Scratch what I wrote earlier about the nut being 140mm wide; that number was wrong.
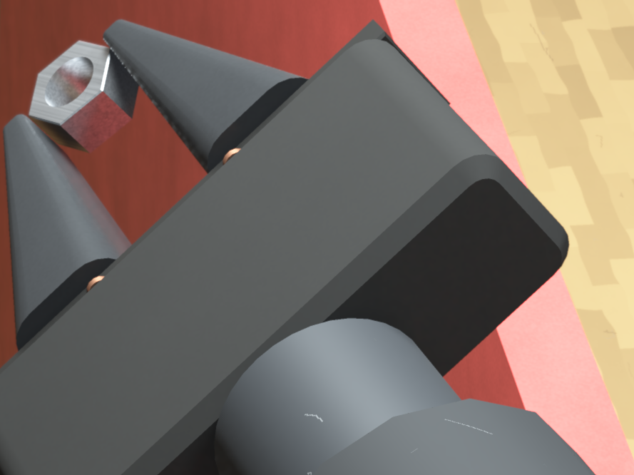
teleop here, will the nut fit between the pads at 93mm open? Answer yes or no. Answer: Yes
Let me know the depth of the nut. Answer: 566mm
